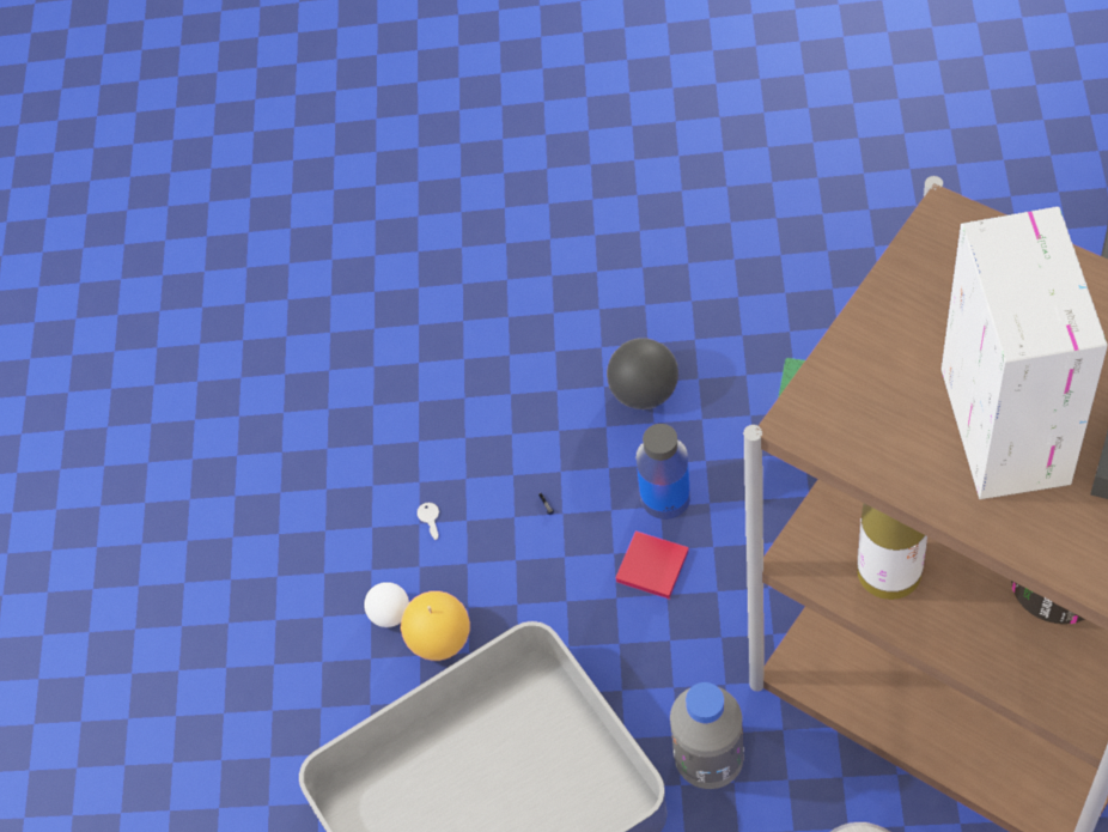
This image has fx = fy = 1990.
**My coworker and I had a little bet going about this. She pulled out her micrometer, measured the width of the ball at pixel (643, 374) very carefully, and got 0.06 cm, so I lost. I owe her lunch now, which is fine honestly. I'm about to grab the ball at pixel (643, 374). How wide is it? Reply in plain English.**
0.06 cm can't be right. It looks like about 0.06 m.

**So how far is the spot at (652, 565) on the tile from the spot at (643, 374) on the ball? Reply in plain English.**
Looks like 0.18 m.

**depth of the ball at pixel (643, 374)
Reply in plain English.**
Somewhere near 1.83 m.

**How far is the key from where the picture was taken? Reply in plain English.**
Looks like 1.86 m.

